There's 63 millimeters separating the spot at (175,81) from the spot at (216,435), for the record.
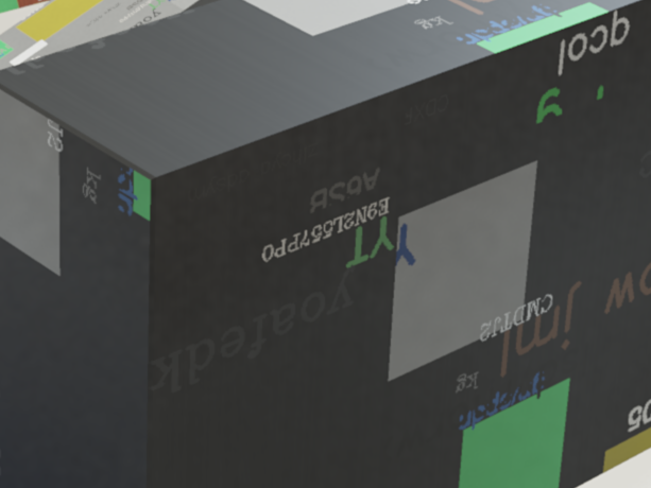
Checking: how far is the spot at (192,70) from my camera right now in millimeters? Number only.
459
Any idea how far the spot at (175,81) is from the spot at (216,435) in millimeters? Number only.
63
